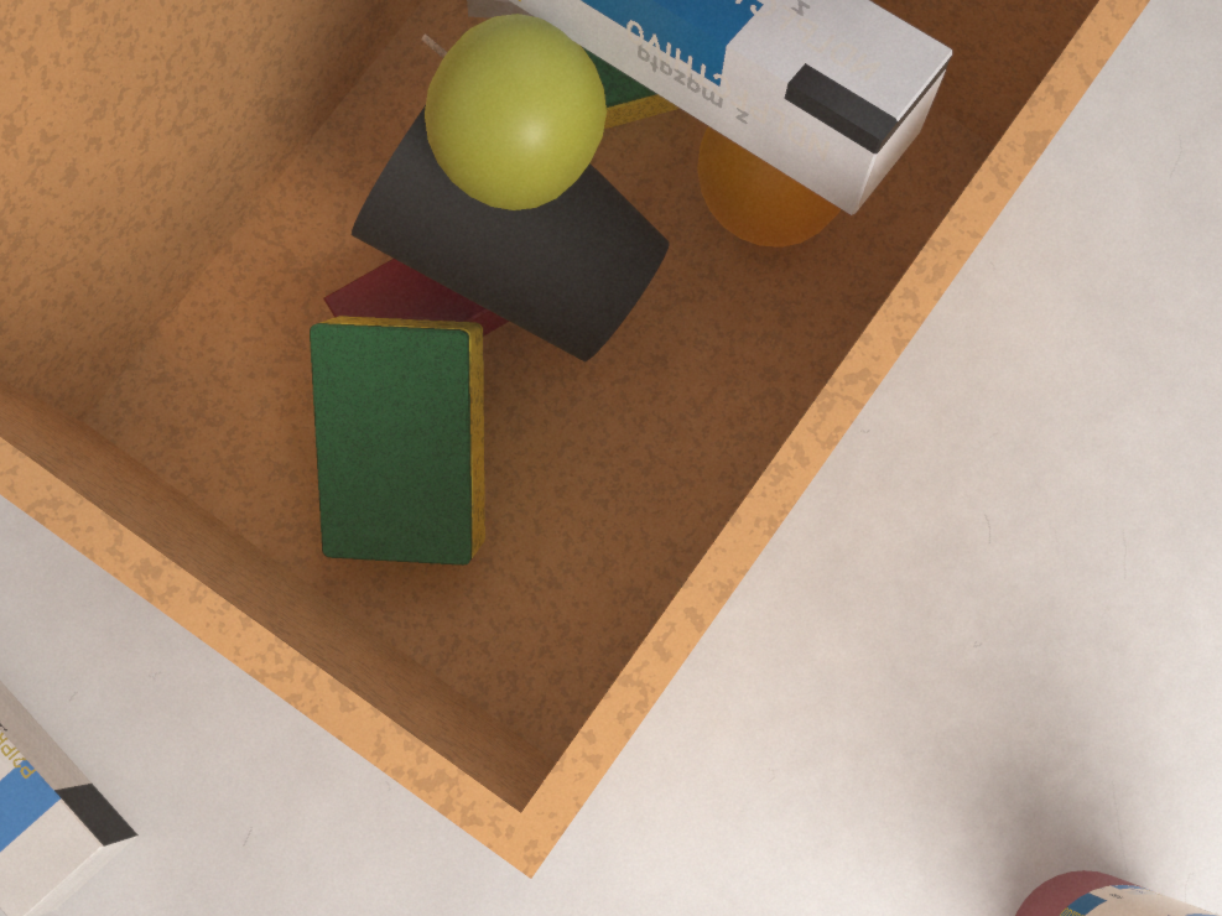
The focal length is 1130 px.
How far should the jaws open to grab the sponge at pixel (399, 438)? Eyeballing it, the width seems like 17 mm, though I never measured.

71 mm

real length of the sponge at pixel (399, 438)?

105 mm

